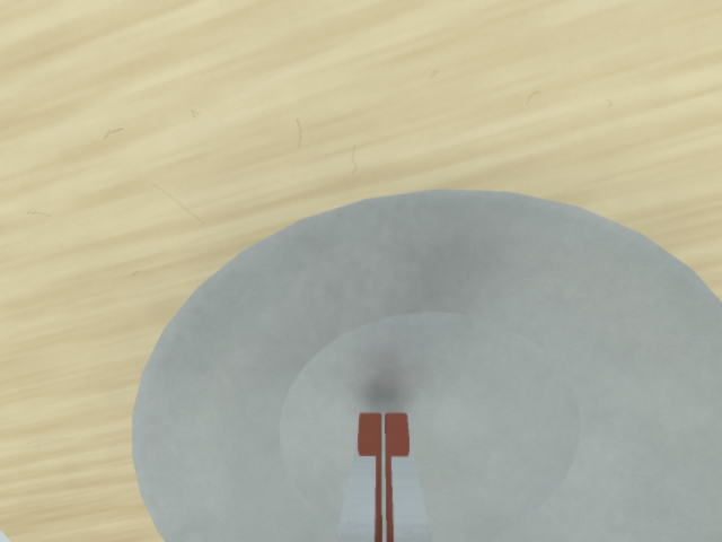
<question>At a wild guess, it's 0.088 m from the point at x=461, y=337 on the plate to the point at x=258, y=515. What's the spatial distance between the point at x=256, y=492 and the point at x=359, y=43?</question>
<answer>0.127 m</answer>
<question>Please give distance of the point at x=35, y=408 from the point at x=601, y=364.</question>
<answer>0.166 m</answer>
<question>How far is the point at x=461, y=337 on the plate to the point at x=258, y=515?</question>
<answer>0.085 m</answer>
